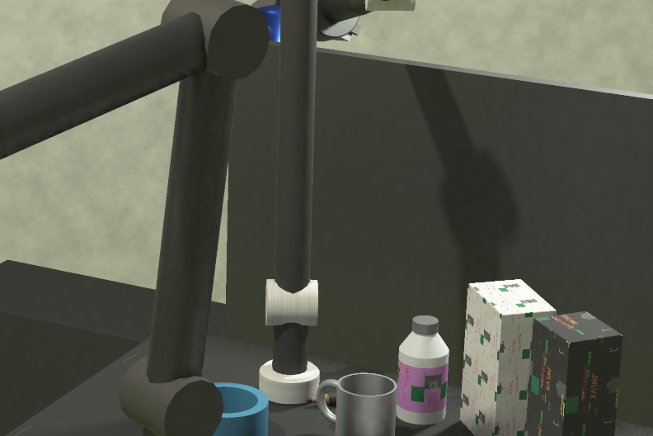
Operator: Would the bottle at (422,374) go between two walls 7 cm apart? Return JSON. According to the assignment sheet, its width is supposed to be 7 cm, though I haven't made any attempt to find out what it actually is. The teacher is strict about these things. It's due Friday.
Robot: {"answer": true}
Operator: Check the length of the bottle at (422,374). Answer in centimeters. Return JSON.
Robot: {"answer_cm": 13}
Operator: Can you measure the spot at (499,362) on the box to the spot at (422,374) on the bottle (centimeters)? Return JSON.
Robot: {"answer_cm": 12}
